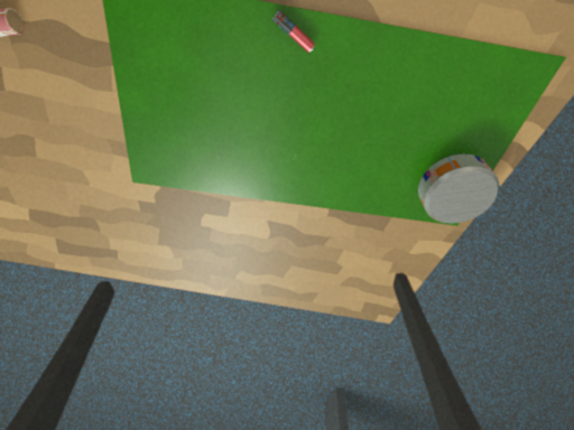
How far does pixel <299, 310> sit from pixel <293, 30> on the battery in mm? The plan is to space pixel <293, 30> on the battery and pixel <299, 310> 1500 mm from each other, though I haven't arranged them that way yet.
My estimate is 1573 mm.
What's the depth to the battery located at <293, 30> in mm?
I'd estimate 317 mm.
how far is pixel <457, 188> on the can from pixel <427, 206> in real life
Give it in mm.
39 mm or so.
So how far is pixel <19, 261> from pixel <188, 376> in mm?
1970 mm or so.
